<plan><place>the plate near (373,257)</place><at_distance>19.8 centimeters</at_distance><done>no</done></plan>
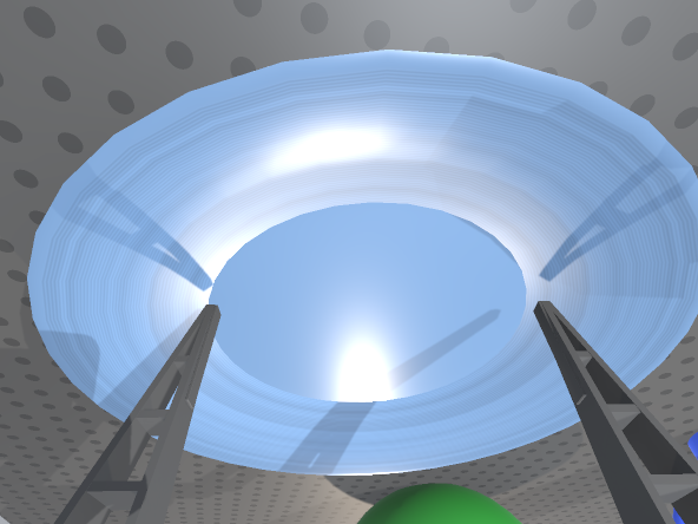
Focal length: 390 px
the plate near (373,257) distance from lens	12.5 centimeters
